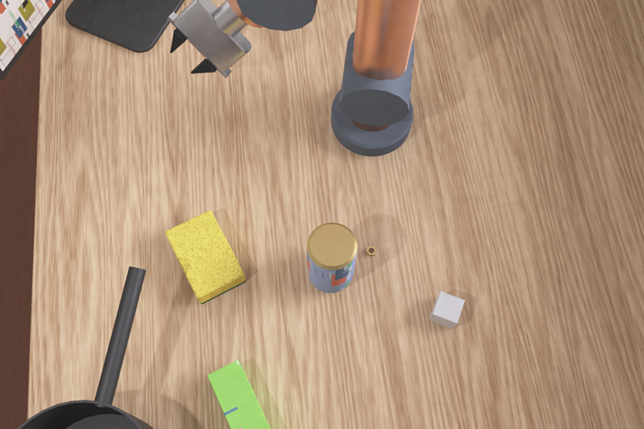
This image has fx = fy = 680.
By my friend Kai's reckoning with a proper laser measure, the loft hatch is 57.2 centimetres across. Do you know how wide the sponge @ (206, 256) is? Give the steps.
Depth ≈ 96.9 cm
Edges: (182, 268), (229, 245)
Span in the image = √((229 − 182)² + (268 − 245)²) = 52 px
Real span = depth × span in the image / focal length = 96.9 × 52 / 680 = 7.4 cm
